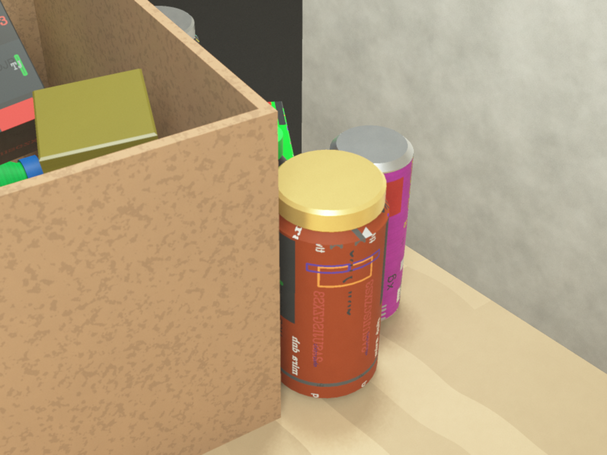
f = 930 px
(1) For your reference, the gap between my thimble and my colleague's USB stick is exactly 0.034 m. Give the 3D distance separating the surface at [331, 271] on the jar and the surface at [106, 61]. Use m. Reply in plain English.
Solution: A string stretched from the surface at [331, 271] on the jar to the surface at [106, 61] would measure 0.231 m.
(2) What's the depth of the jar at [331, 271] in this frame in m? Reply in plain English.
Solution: Measured from the camera, the jar at [331, 271] is 0.524 m away.
